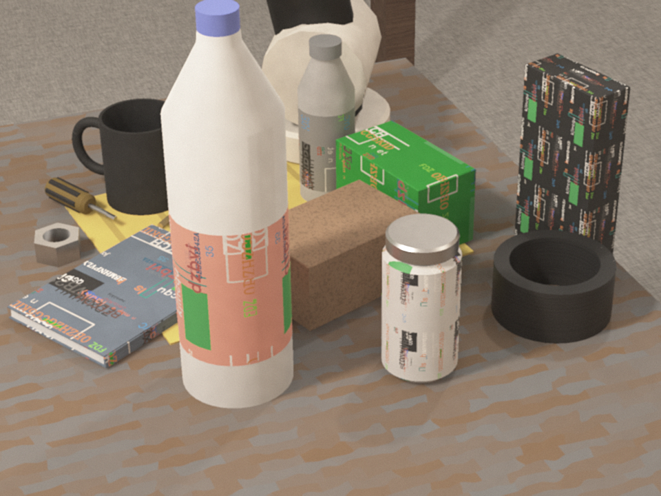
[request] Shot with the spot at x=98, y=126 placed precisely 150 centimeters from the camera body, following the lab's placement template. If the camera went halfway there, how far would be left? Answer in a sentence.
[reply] It works out to 75 centimeters.
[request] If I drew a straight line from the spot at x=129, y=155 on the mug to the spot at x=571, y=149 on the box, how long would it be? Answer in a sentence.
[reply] I get 44.1 centimeters.
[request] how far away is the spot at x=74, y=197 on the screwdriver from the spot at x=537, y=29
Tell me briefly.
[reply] 225.2 centimeters
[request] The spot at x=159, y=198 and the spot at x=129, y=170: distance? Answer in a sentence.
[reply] I get 4.4 centimeters.
